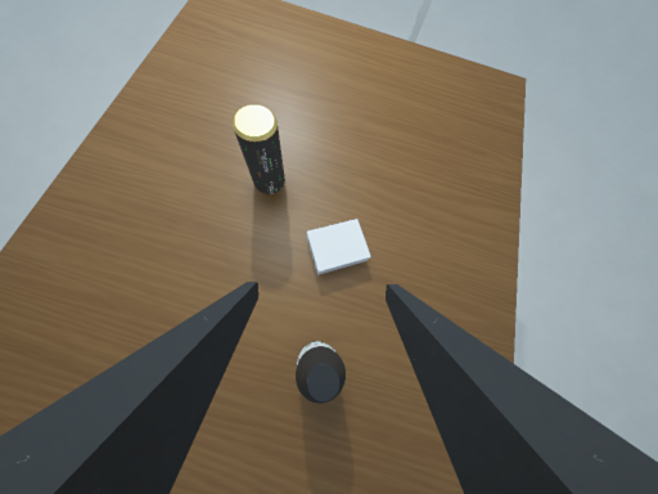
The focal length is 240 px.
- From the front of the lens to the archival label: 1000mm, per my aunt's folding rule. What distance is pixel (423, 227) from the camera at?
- 420mm
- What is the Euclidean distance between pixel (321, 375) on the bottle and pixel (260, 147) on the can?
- 263mm
